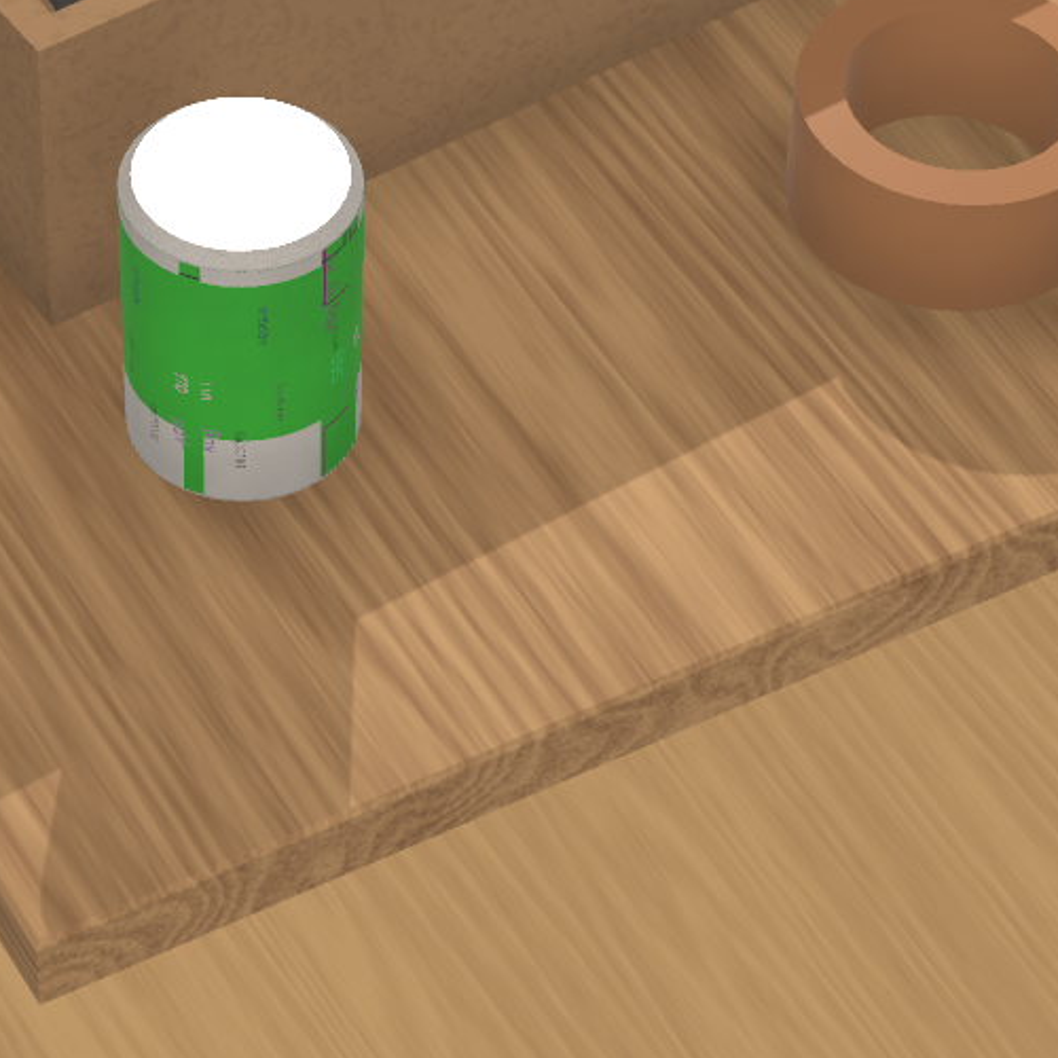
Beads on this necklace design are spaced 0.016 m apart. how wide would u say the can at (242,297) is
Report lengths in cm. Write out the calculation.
Distance from the camera ≈ 156.5 cm
Opposite edges: (121, 299), (362, 299)
Size in pixels = 362 − 121 = 241 px
Focal length ≈ 5170 px
Real size = distance from the camera × size in pixels / focal length = 156.5 × 241 / 5170 = 7.3 cm
